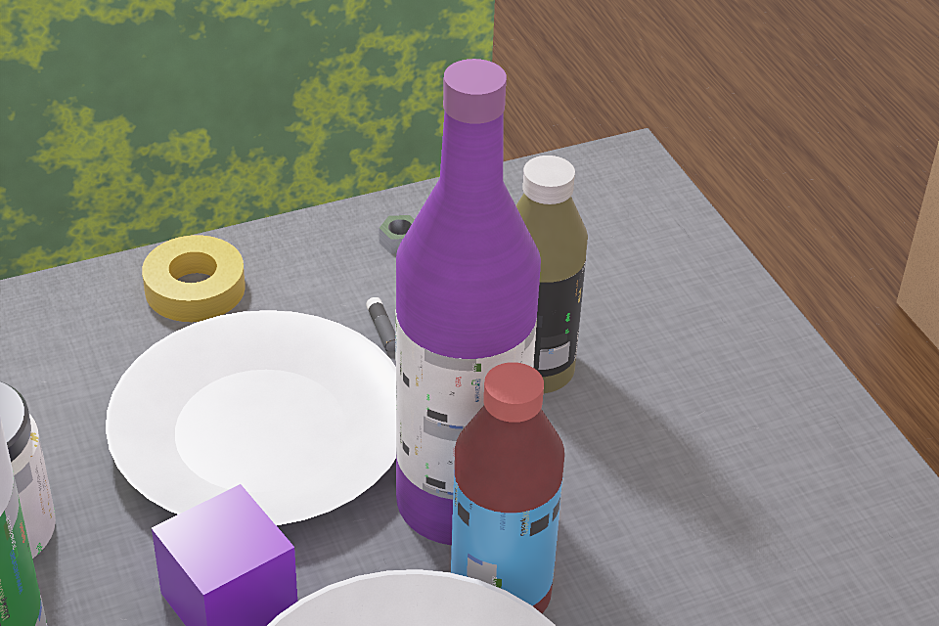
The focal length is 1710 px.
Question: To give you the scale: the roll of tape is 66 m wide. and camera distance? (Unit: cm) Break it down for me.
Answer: 66 m can't be right, so I'll go by the picture.
Actual size ≈ 6.6 cm
Opposite edges: (144, 283), (244, 273)
Size in the image = √((244 - 144)² + (283 - 273)²) = 100 px
Distance = focal length · actual size / size in the image = 1710 · 6.6 / 100 = 112.9 cm
